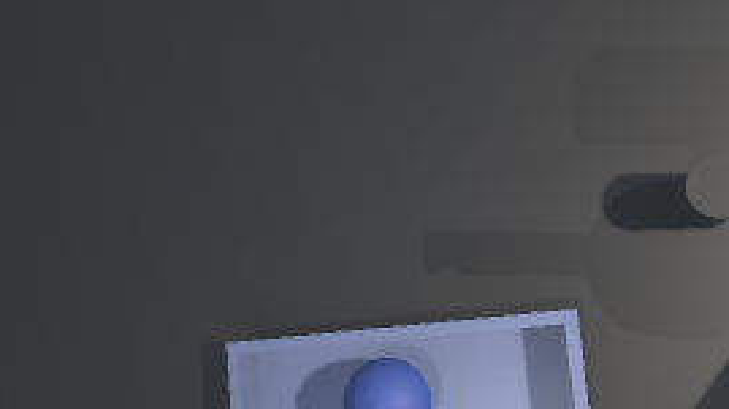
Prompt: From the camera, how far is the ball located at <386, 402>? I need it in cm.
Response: 29.6 centimetres.

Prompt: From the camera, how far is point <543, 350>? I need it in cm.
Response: 31.8 centimetres.

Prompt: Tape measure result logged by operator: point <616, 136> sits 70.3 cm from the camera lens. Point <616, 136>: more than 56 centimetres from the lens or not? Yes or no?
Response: Yes.

